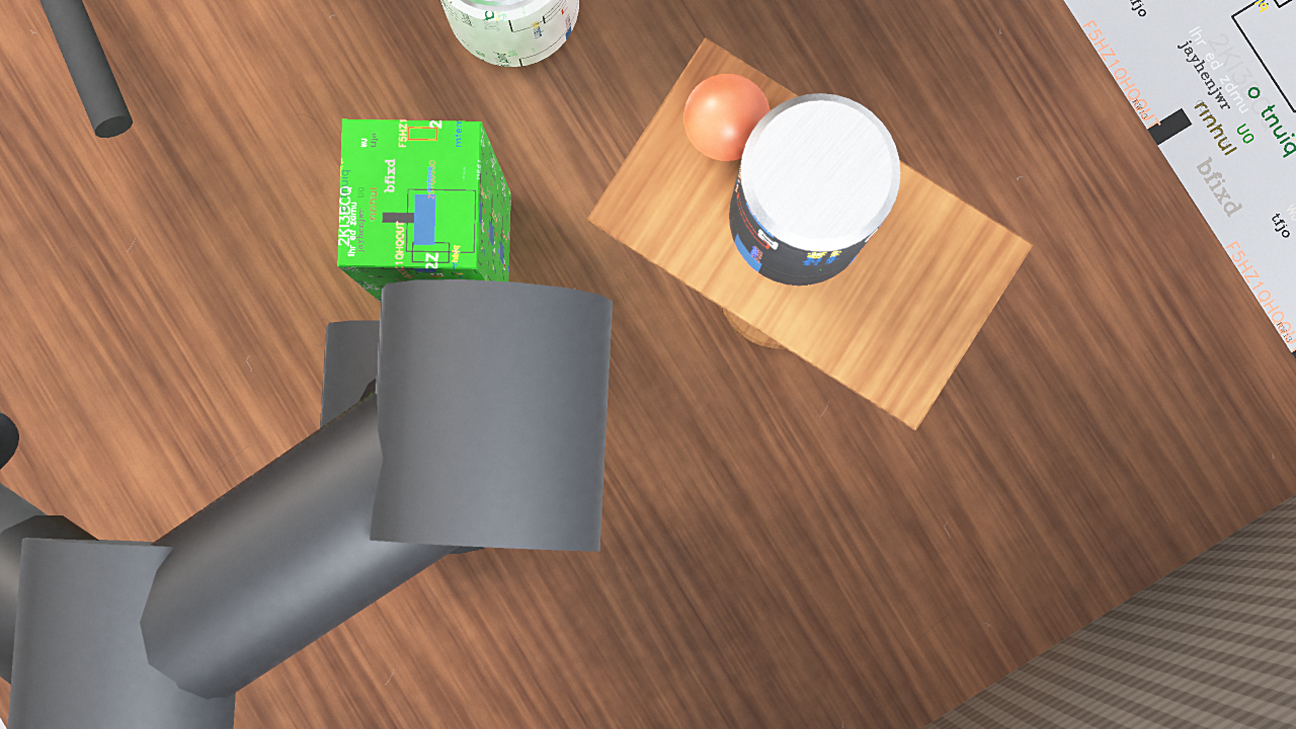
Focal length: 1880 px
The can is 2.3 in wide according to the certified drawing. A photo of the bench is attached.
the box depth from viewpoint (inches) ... 32.3
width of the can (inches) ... 2.3
